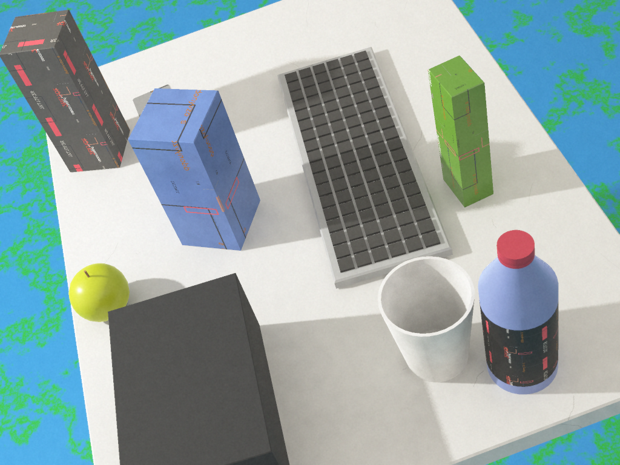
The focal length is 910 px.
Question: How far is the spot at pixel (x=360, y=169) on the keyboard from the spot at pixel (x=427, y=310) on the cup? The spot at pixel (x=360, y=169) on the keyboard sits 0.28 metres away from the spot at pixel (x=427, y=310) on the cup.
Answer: I'll go with the given 0.28 metres.

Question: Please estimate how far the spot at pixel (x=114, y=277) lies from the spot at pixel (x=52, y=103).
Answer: I get 0.3 metres.

